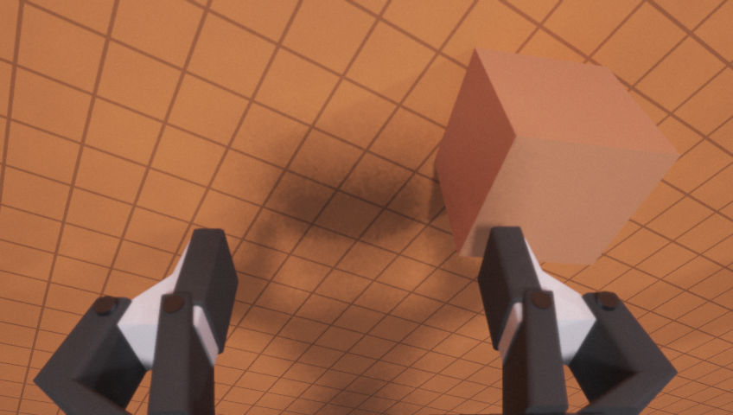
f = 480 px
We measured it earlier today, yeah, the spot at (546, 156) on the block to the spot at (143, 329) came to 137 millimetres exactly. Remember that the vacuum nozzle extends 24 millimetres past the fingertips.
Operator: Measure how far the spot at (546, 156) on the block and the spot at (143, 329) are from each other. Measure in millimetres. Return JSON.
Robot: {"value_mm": 137}
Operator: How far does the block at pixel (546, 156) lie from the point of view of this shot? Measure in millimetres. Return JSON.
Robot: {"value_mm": 161}
